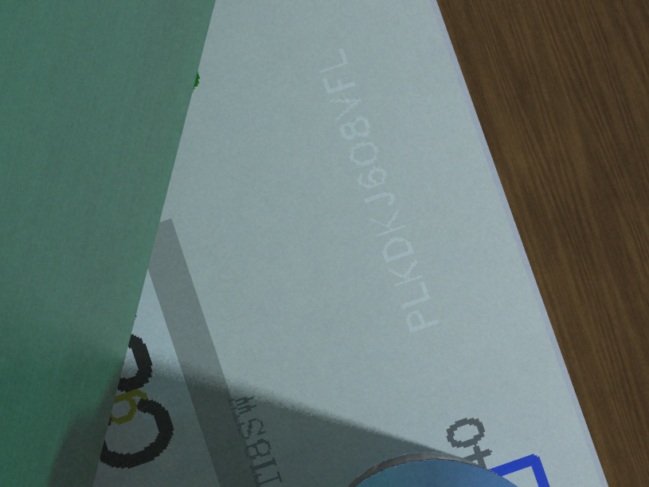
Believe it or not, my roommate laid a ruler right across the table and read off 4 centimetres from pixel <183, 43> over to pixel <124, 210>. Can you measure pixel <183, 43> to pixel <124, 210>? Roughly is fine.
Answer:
4 centimetres
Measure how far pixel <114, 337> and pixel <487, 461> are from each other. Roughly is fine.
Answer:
8 centimetres
